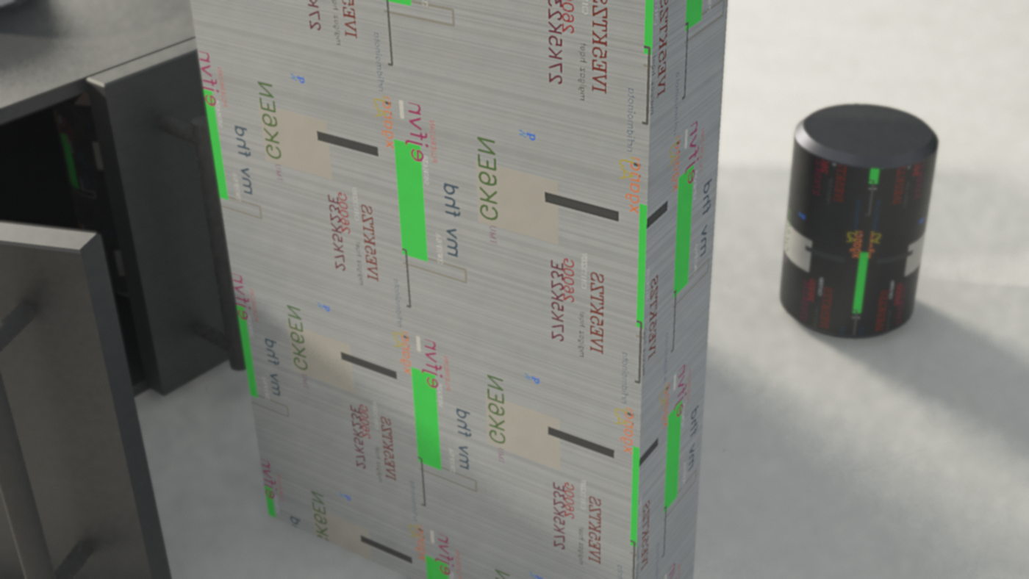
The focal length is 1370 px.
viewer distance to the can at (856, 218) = 28 in
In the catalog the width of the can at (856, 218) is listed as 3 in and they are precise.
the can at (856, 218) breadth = 3 in
